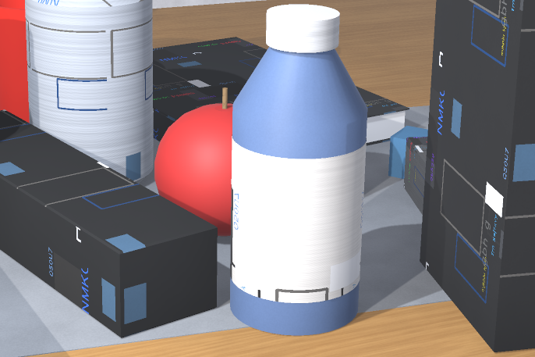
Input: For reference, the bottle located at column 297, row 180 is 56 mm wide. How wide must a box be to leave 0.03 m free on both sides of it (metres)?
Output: 0.116 m
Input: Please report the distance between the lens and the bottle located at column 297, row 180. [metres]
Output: 0.523 m
